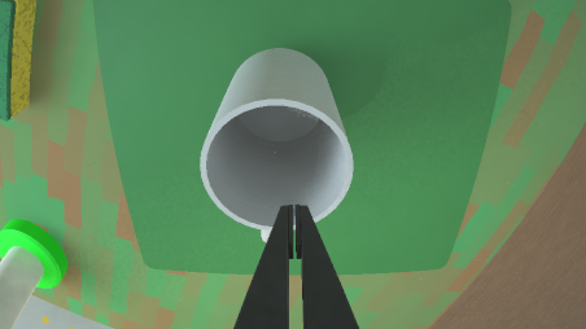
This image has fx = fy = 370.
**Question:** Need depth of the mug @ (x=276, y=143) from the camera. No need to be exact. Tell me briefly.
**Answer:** The depth is 11 inches.

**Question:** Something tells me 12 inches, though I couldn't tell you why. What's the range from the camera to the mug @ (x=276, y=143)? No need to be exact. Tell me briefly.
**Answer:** The camera is 11 inches from the mug @ (x=276, y=143).

